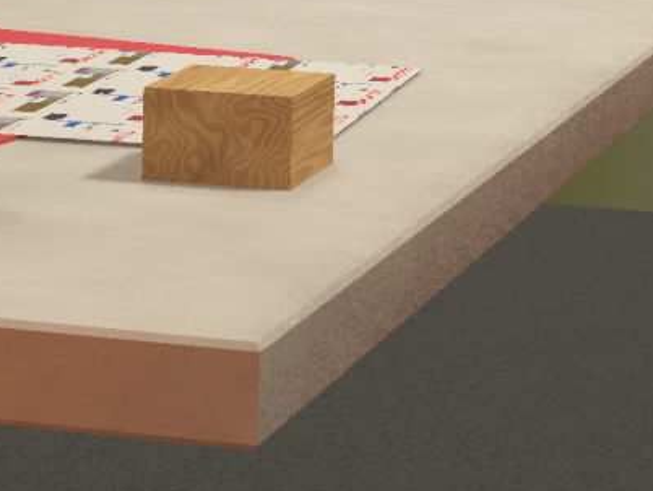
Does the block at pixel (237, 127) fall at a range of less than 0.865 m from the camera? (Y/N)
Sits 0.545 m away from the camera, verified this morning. Y.
